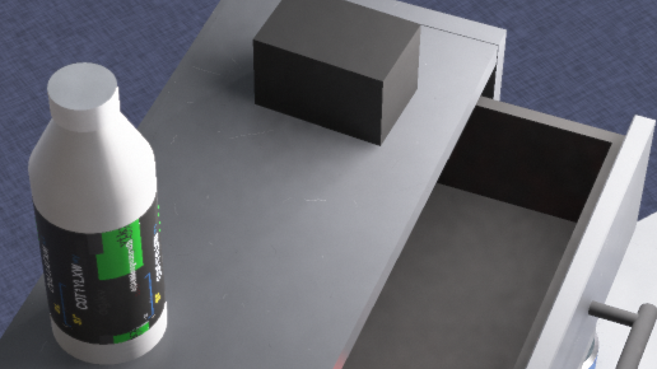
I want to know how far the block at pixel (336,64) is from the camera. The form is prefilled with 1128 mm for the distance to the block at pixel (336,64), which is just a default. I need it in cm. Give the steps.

True size ≈ 9.3 cm
Edge pixels: (254, 36), (415, 90)
Size in the image = √((415 - 254)² + (90 - 36)²) = 170 px
Focal length ≈ 2030 px
Depth = focal length × true size / size in the image = 2030 × 9.3 / 170 = 111.1 cm
